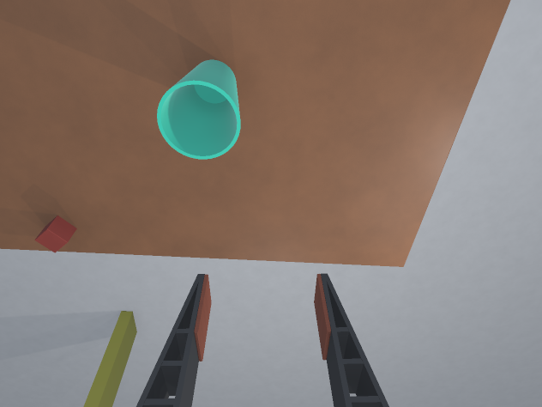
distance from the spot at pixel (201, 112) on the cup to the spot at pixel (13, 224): 13 inches
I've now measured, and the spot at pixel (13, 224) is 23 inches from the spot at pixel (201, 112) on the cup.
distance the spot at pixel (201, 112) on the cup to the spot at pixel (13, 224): 23 inches
